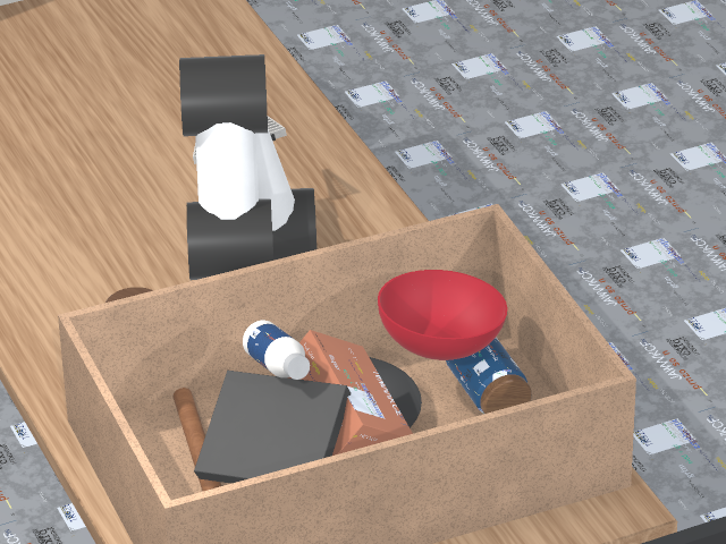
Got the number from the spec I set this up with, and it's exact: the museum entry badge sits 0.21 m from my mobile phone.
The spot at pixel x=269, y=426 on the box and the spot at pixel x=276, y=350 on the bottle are 0.09 m apart.
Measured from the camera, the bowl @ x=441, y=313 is 3.89 m away.
